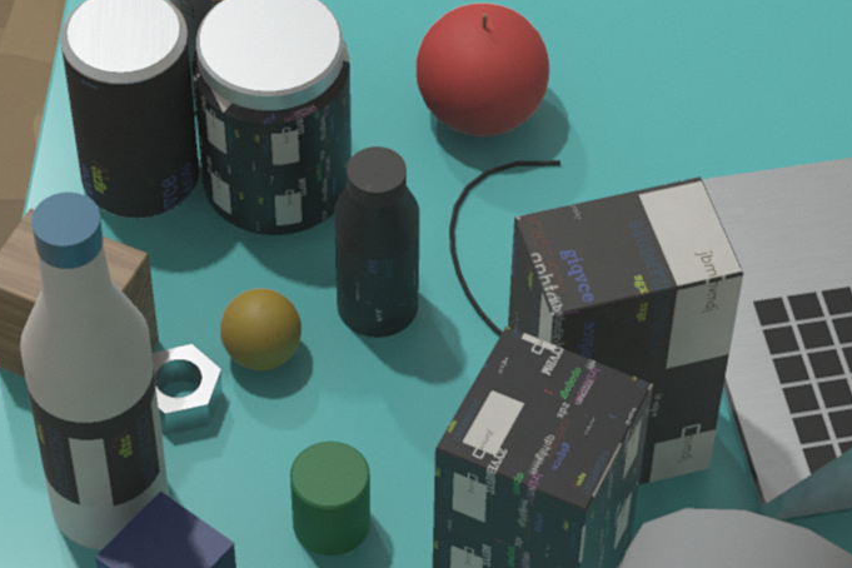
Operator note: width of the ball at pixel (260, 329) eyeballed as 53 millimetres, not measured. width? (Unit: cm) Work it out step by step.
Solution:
Depth ≈ 134.5 cm
Edge pixels: (220, 329), (300, 329)
Apparent span = 300 - 220 = 80 px
Focal length ≈ 2590 px
Actual span = depth × apparent span / focal length = 134.5 × 80 / 2590 = 4.2 cm
